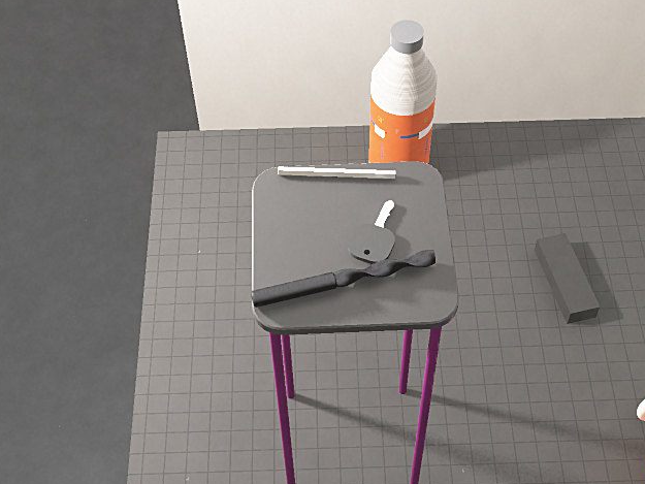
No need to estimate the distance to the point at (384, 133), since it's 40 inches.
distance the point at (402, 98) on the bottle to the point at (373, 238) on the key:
13.3 inches
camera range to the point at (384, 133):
40 inches
